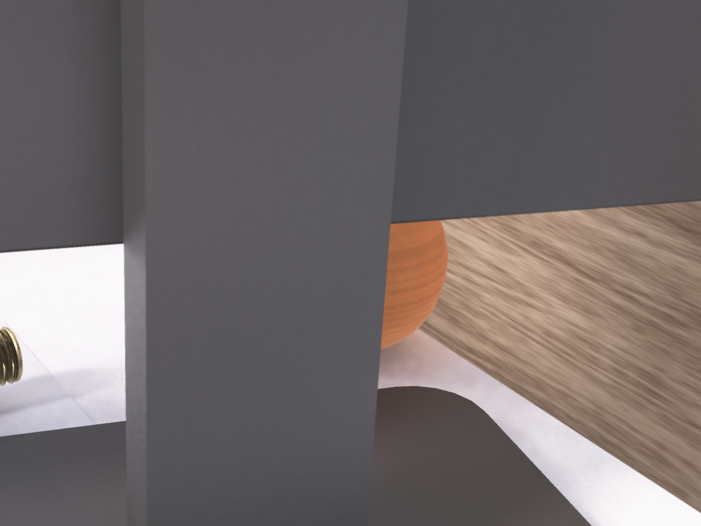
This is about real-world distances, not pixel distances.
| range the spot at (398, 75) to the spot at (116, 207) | 0.071 m |
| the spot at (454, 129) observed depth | 0.292 m |
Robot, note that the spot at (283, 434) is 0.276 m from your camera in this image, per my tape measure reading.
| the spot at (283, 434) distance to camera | 0.276 m |
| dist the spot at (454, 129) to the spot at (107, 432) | 0.163 m |
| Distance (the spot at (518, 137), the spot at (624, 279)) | 0.447 m |
